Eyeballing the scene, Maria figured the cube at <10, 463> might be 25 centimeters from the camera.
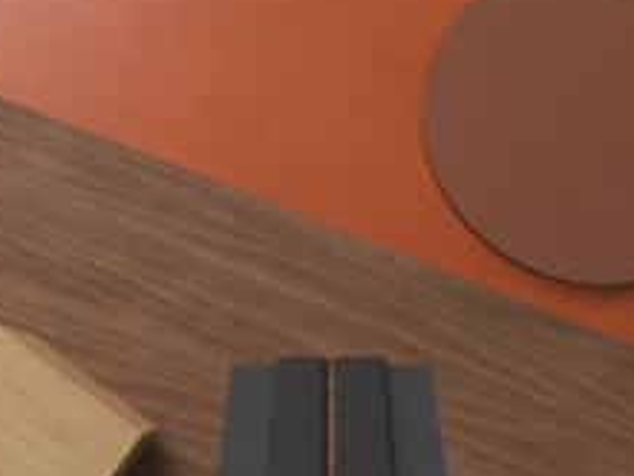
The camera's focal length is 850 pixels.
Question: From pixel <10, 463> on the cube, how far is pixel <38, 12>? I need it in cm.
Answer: 13 centimeters

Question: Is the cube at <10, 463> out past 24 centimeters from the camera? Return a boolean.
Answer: false

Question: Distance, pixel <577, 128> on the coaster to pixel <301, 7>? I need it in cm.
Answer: 9 centimeters

